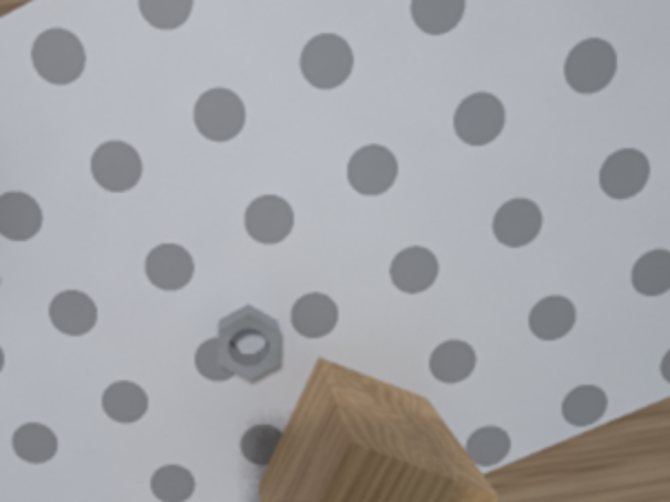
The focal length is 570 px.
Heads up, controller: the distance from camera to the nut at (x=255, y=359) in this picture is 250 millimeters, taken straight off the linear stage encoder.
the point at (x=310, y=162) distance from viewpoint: 245 millimeters
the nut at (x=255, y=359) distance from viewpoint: 250 millimeters
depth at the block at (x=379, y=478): 196 millimeters
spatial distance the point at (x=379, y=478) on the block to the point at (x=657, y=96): 197 millimeters
